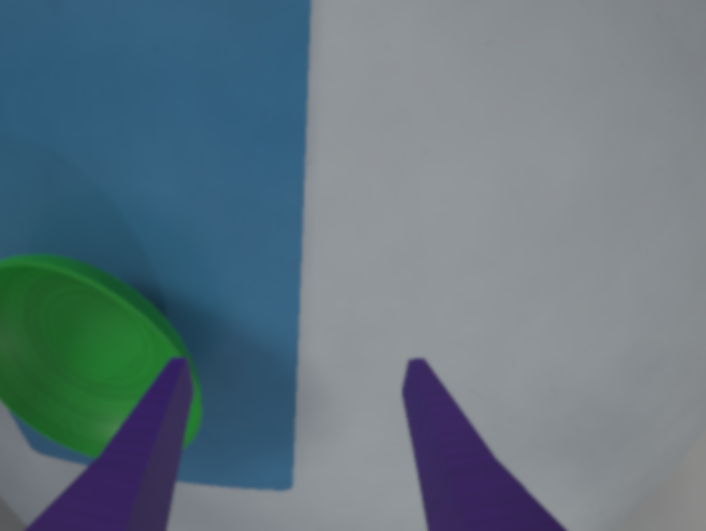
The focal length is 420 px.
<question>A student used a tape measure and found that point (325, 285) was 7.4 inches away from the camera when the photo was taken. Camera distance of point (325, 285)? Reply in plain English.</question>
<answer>Using the given value, 7.4 inches.</answer>
